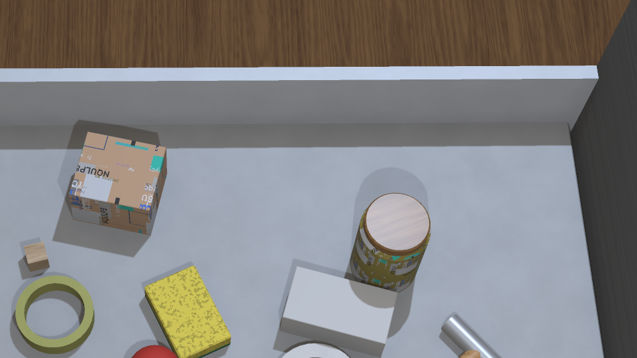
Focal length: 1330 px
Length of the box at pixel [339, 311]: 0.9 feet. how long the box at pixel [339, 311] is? 0.9 feet.
